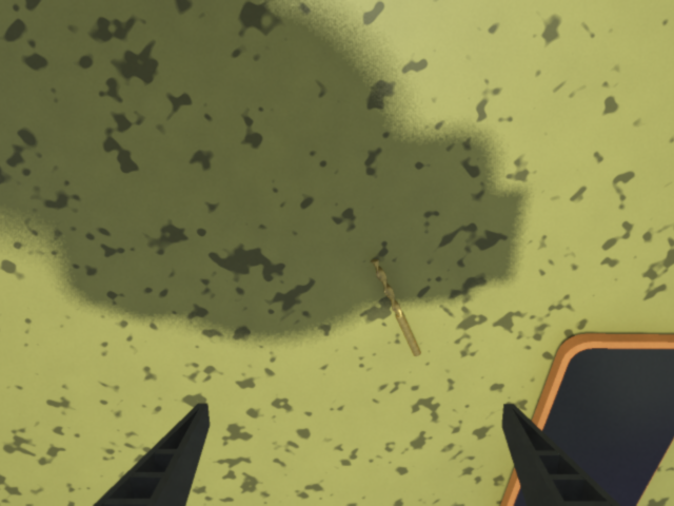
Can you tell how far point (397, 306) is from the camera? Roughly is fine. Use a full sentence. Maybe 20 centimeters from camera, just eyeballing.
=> Point (397, 306) is at a depth of 23 centimeters.
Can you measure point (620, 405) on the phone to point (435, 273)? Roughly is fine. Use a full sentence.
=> A string stretched from point (620, 405) on the phone to point (435, 273) would measure 11 centimeters.
